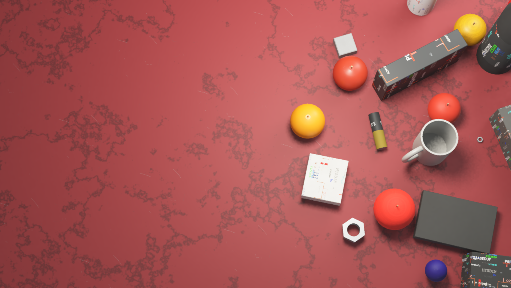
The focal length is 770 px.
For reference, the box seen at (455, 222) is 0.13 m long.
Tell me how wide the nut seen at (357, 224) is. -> Roughly 0.04 m
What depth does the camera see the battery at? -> Roughly 1.37 m
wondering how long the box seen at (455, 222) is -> 0.13 m
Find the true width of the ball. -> Roughly 0.04 m
